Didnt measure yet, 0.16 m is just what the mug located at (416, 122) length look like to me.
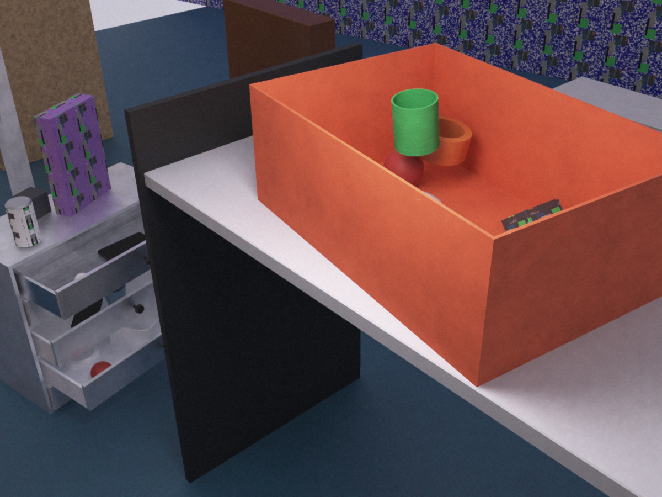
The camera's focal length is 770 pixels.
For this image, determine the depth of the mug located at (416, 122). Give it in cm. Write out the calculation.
Physical size ≈ 11.7 cm
Endpoints: (414, 89), (416, 155)
Apparent size = √((416 - 414)² + (155 - 89)²) = 66 px
Distance = focal length × physical size / apparent size = 770 × 11.7 / 66 = 136.5 cm
